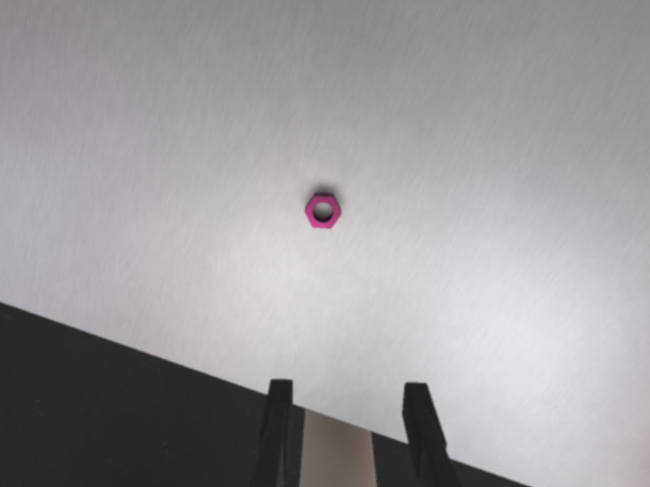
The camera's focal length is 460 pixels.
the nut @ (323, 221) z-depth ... 37 cm.
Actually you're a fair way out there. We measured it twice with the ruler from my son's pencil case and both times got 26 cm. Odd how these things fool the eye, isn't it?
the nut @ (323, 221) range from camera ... 26 cm.
